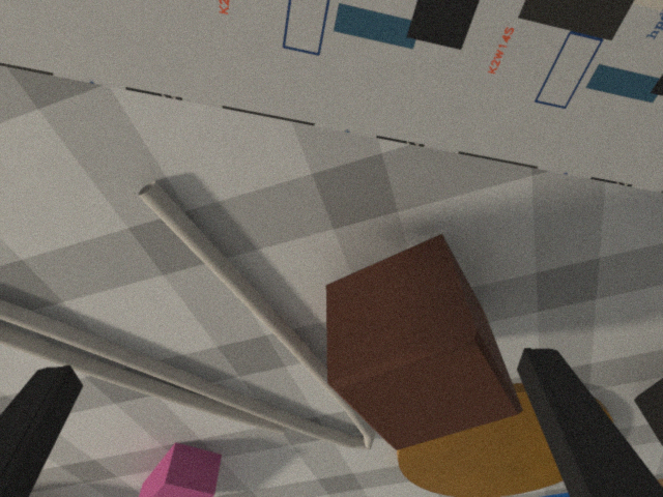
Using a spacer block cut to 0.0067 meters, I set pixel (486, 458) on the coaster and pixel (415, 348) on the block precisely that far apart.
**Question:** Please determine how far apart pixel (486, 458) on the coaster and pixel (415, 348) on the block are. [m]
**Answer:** Roughly 0.134 meters. The 0.0067 meters figure must have the wrong number or unit.

